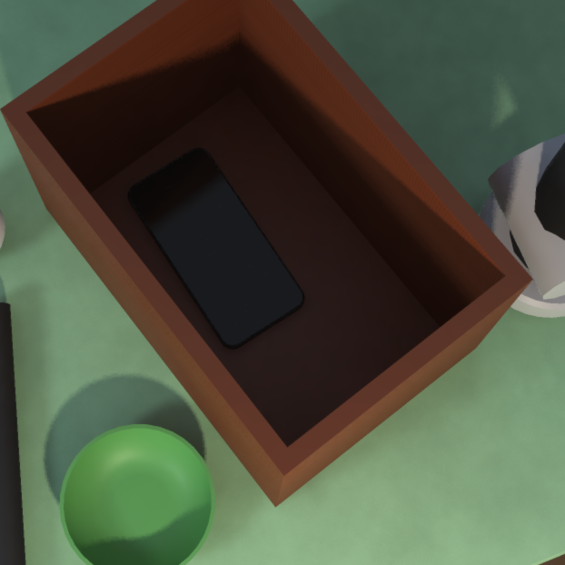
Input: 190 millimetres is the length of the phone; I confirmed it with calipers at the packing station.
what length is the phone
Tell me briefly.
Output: The true length of the phone, not its pixel size, is 190 millimetres.
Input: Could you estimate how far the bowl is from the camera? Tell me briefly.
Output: The z-distance from the camera to the bowl is 1248 millimetres.
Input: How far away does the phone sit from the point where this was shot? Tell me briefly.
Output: In camera coordinates, the phone has a depth of 1308 millimetres.
